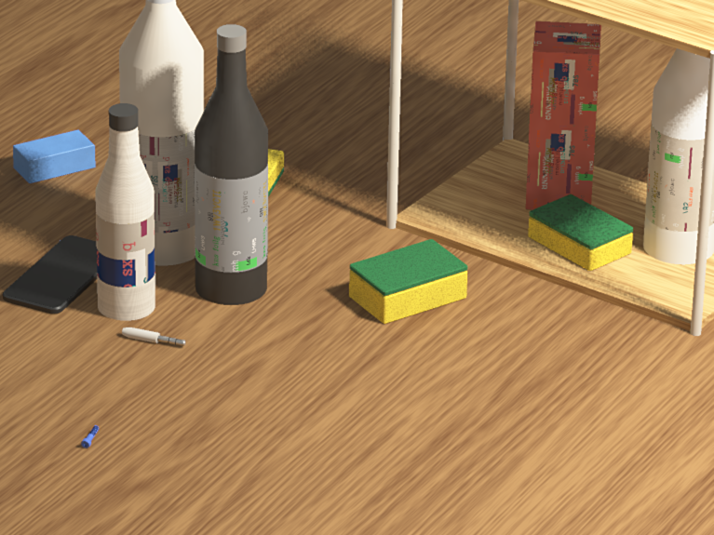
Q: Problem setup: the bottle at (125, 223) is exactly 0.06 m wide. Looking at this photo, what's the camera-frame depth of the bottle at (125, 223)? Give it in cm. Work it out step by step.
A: Real span ≈ 6.0 cm (from the question)
Opposite edges: (96, 212), (153, 211)
Apparent span = √((153 − 96)² + (212 − 211)²) = 57 px
Focal length ≈ 3760 px
Depth = focal length × real span ÷ apparent span = 3760 × 6.0 ÷ 57 = 395.8 cm
